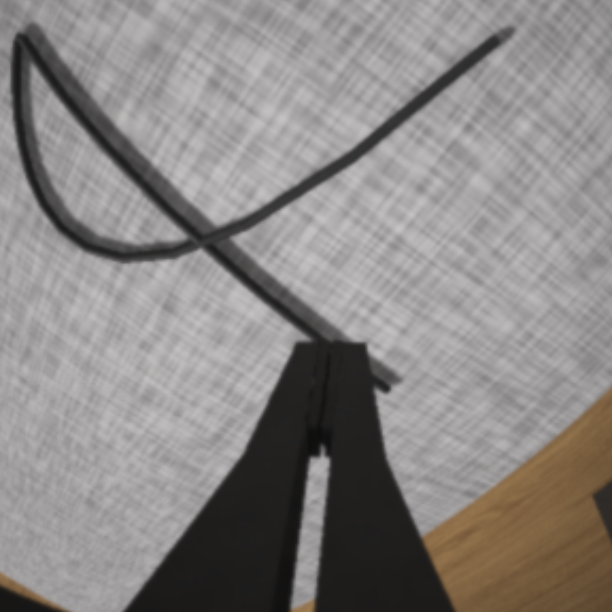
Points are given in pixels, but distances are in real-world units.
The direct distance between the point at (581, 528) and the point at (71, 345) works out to 169 centimetres.
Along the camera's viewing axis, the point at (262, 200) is 18 centimetres out.
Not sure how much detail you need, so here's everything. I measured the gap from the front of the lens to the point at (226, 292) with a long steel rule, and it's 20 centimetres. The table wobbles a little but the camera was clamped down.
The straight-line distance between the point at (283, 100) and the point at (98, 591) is 49 centimetres.
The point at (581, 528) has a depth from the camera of 129 centimetres.
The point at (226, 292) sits 20 centimetres from the camera.
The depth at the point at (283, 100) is 16 centimetres.
